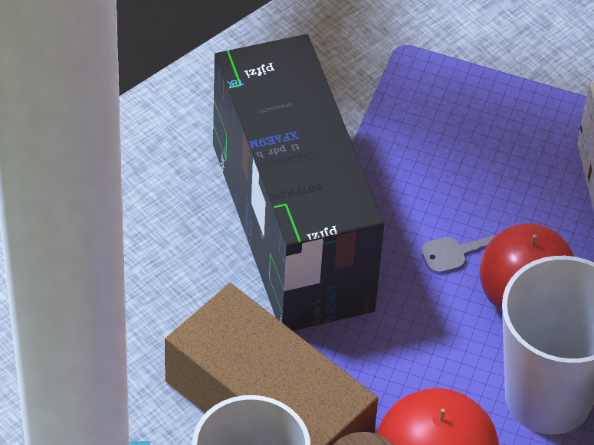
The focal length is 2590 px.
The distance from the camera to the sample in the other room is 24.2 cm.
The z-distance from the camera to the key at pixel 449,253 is 170.4 cm.
